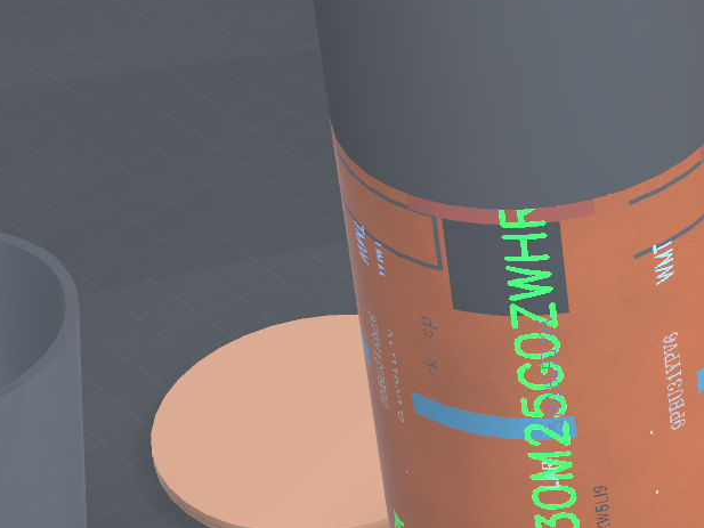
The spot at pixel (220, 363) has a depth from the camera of 105.4 cm.
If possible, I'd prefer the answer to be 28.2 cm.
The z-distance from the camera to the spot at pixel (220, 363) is 105.4 cm.
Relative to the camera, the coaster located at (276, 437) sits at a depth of 102.6 cm.
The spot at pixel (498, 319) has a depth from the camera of 85 cm.
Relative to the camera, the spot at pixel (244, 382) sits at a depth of 104.6 cm.
